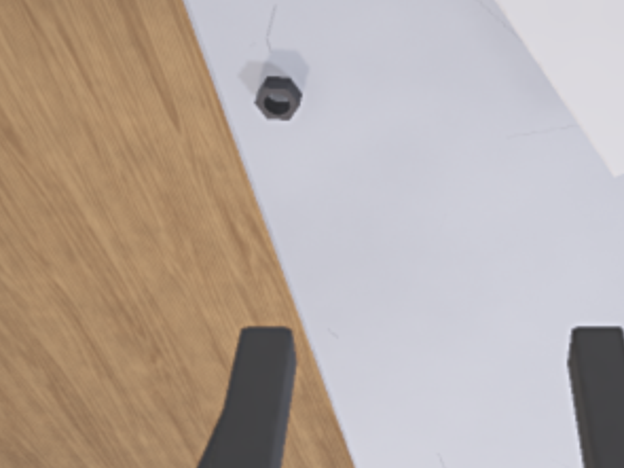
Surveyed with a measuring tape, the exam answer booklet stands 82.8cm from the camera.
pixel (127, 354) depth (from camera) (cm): 179.7
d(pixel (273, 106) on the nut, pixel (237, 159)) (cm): 117.6
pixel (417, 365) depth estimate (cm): 30.1
